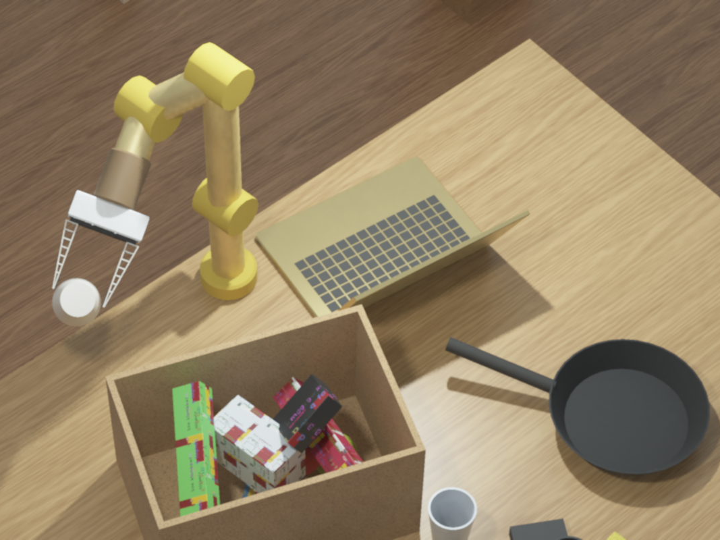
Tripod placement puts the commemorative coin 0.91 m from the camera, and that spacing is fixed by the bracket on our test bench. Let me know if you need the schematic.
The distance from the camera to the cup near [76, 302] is 3.14 m.
